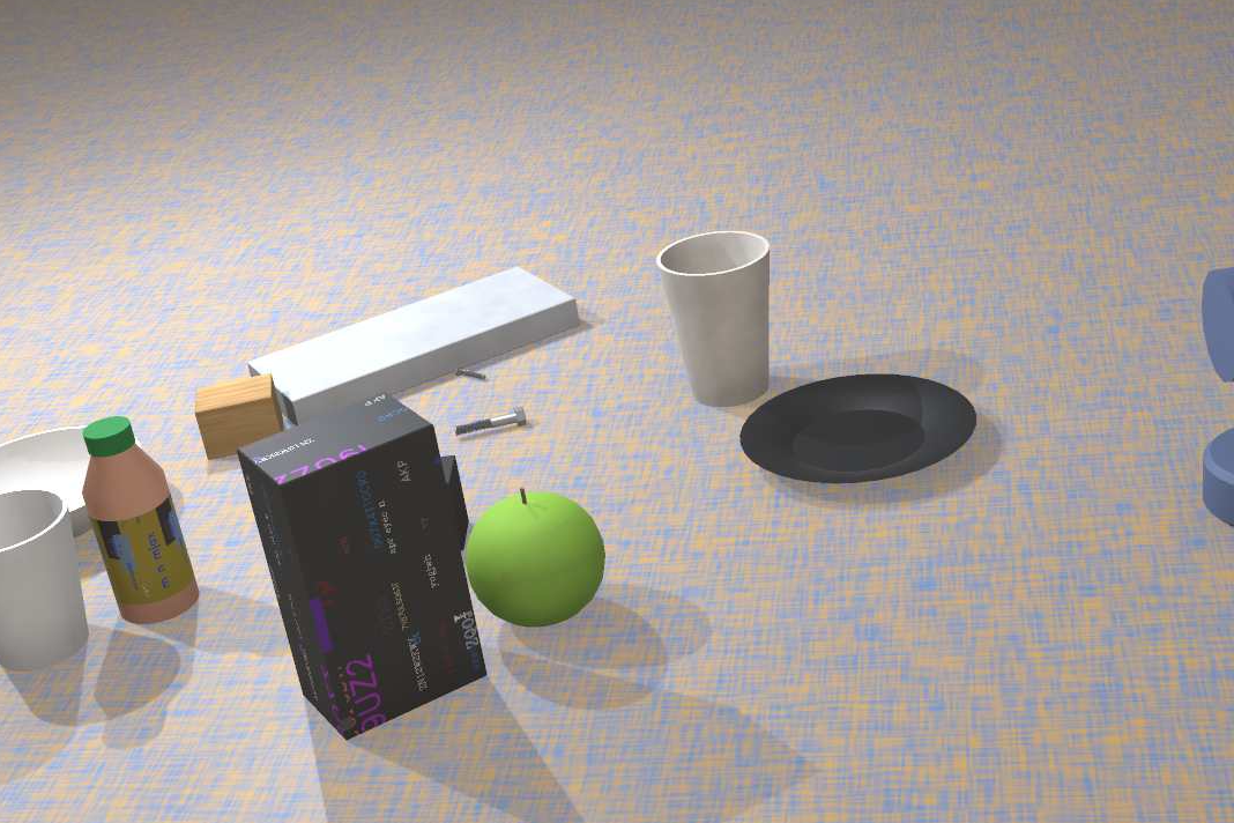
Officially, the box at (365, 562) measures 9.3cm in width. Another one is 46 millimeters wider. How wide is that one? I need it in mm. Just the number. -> 139
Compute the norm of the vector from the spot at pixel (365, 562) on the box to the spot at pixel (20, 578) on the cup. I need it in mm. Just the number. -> 222
